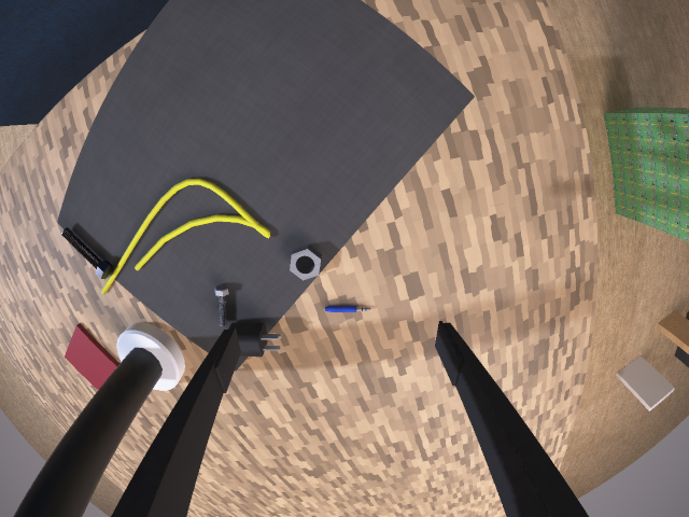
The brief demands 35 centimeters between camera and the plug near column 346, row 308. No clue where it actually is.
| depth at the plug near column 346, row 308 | 28.9 centimeters |
